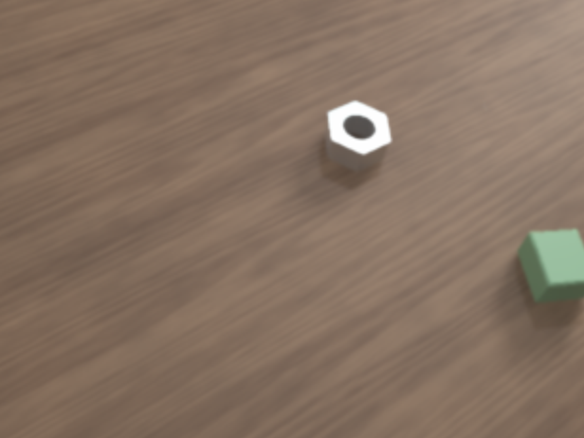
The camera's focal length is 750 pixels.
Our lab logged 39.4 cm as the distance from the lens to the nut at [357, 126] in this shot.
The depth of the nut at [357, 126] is 39.4 cm.
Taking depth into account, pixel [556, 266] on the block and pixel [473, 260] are 4 cm apart.
